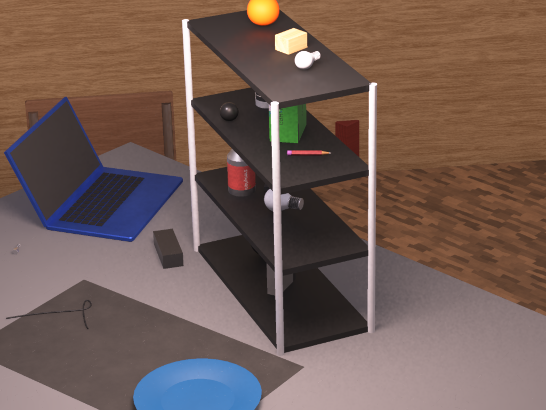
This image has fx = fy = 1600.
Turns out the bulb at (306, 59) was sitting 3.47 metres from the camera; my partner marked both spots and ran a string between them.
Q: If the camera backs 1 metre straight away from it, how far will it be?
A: 4.47 metres
